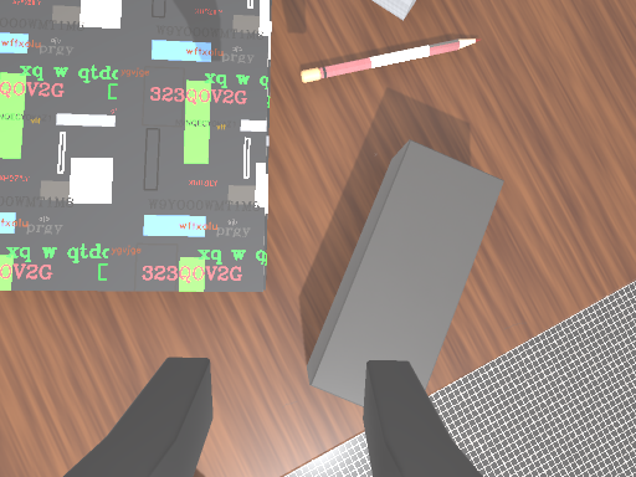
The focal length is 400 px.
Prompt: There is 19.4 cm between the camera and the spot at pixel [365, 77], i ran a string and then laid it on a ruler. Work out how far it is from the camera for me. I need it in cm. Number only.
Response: 19.4

